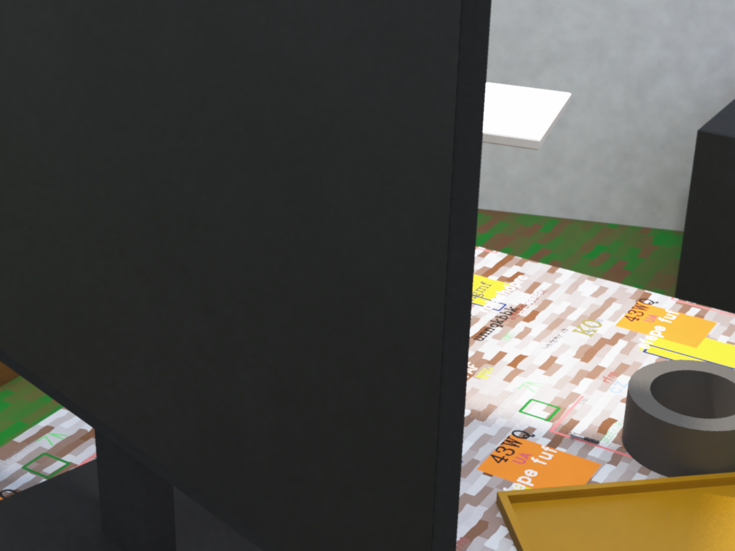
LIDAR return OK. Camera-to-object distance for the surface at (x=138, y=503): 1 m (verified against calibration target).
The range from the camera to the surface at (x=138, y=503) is 1 m.
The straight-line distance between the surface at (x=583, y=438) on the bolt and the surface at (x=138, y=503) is 0.409 m.
